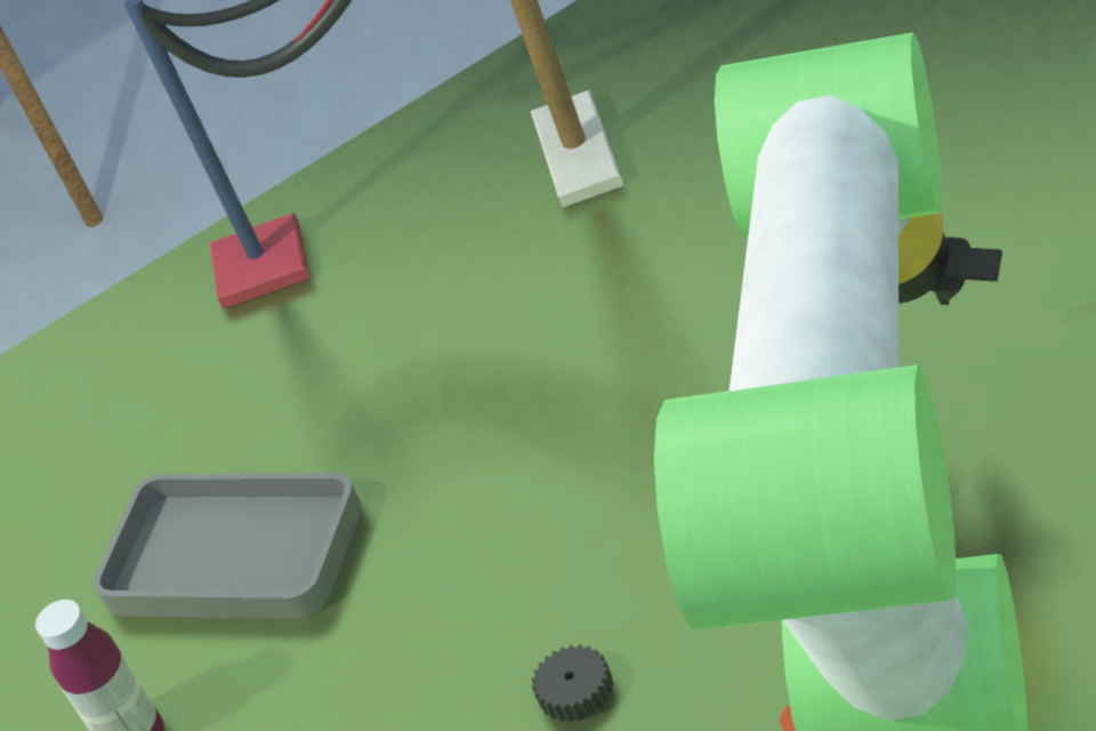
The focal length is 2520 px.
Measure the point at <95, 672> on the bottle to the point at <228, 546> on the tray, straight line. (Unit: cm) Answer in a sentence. Taking depth into account, the point at <95, 672> on the bottle and the point at <228, 546> on the tray are 20 cm apart.
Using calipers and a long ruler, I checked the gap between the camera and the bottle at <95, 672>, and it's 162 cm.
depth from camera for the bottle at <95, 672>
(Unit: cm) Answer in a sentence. The bottle at <95, 672> has a depth from the camera of 162 cm.
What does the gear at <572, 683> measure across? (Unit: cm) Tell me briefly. Edge to edge, the gear at <572, 683> spans 5 cm.
